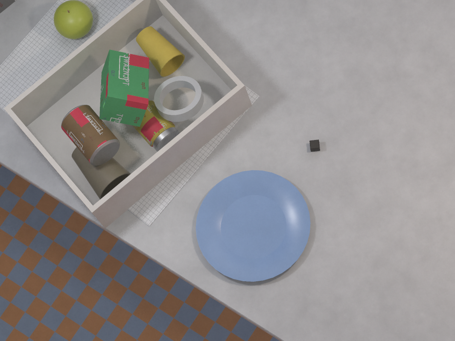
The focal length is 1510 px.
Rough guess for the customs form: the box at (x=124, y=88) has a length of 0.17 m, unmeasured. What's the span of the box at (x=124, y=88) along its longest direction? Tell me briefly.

Roughly 0.15 m.

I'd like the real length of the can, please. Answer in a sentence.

It comes to about 0.13 m.

